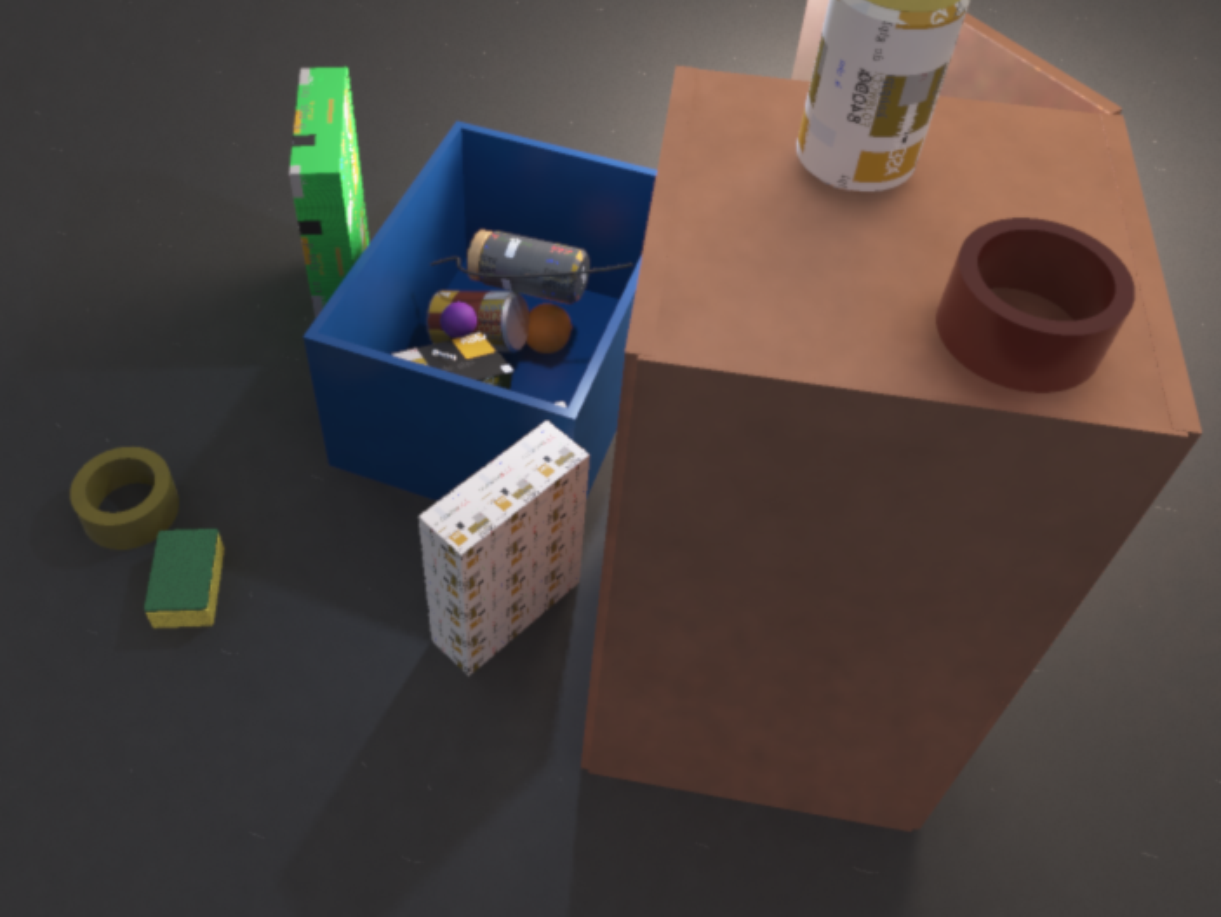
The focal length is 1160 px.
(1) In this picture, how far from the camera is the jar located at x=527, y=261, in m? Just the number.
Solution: 1.39
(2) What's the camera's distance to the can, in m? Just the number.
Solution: 1.4
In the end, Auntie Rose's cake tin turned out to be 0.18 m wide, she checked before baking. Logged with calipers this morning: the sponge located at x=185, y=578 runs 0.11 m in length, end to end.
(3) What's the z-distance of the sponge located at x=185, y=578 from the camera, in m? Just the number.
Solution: 1.3
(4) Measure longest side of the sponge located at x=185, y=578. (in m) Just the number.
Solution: 0.11
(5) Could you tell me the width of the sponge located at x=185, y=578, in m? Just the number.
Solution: 0.08
